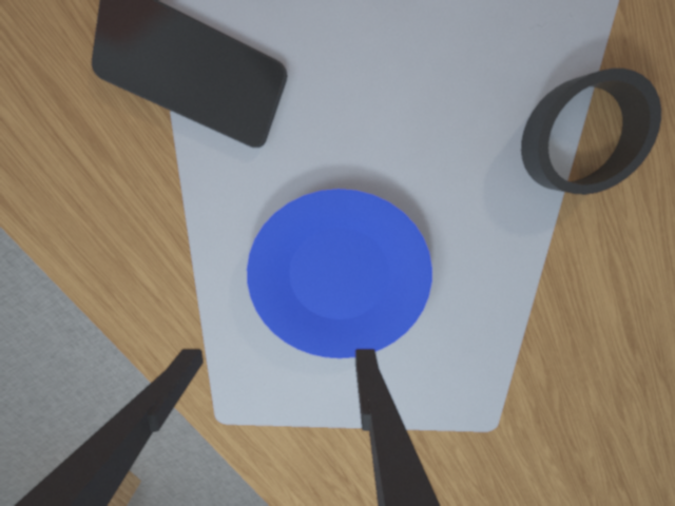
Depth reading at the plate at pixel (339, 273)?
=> 294 millimetres
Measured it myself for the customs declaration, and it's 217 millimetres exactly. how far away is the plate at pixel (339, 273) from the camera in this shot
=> 217 millimetres
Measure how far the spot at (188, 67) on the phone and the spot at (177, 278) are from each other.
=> 142 millimetres
